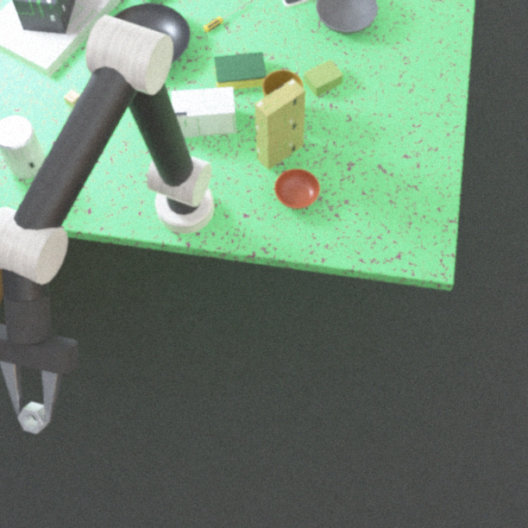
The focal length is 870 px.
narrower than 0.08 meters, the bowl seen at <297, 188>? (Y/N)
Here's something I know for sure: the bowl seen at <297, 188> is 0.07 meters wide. Y
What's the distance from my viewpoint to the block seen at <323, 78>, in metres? 1.5 meters
